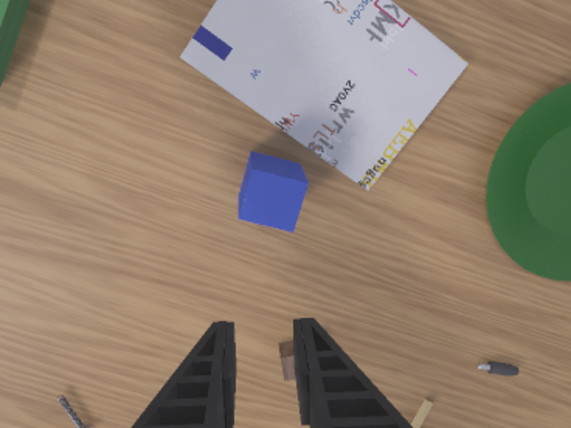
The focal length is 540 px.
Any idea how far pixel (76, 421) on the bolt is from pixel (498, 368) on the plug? ~36.9cm.
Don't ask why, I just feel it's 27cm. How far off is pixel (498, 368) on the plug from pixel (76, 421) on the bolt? ~36.9cm.
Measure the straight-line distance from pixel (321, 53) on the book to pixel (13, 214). ~26.7cm.
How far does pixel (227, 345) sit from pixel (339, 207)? ~30.3cm.
